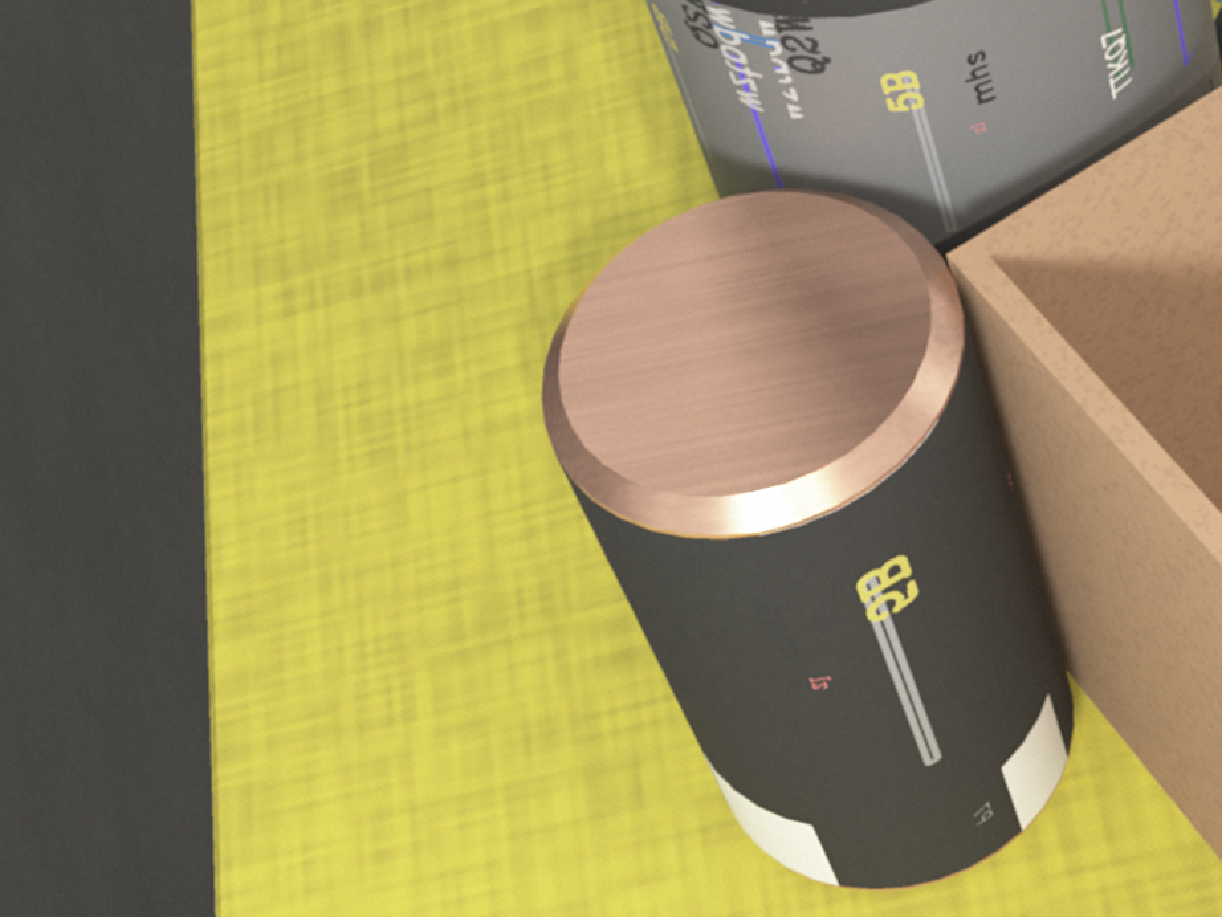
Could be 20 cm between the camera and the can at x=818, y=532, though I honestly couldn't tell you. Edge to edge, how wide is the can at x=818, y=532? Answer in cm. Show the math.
Depth: about 46.2 cm
Edges: (626, 598), (1013, 488)
Size in pixels = sqrt((1013 - 626)^2 + (598 - 488)^2) = 402 px
Focal length: about 2910 px
True size = depth * size in pixels / focal length = 46.2 * 402 / 2910 = 6.4 cm
